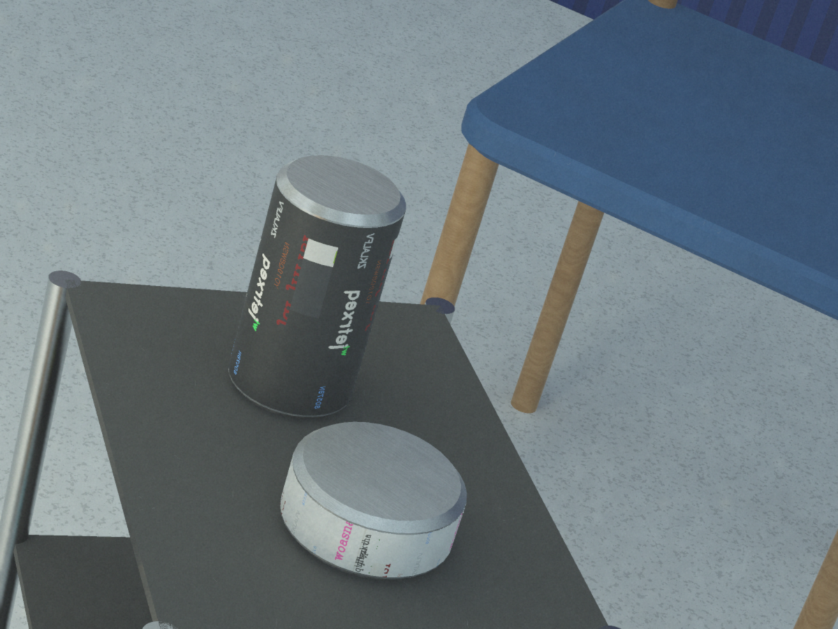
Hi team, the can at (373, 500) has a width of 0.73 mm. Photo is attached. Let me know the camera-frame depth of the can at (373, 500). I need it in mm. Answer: 973 mm
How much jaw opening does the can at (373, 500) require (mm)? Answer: 0.73 mm can't be right. It looks like about 83 mm.
